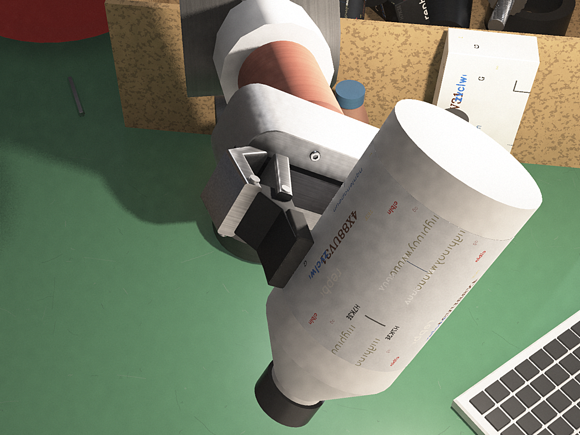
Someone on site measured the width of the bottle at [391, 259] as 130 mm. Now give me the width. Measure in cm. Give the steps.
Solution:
Real size = 13.0 cm (your figure)
No estimate is needed, so the answer is 13.0 cm.
